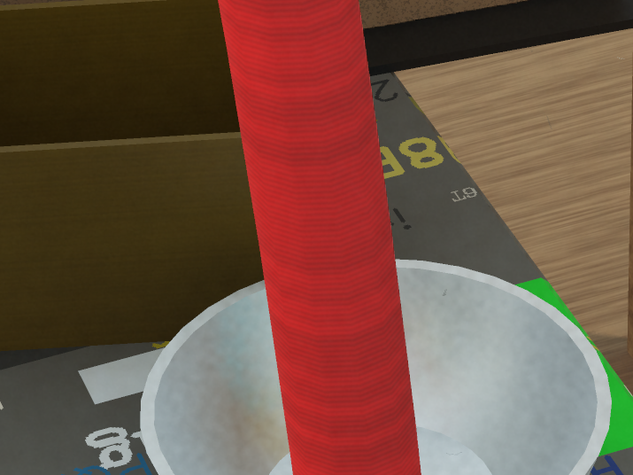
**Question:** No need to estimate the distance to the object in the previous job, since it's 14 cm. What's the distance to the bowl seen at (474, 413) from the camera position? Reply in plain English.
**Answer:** Roughly 69 cm.

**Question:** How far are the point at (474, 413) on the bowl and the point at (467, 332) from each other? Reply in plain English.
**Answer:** It comes to 1.8 cm.

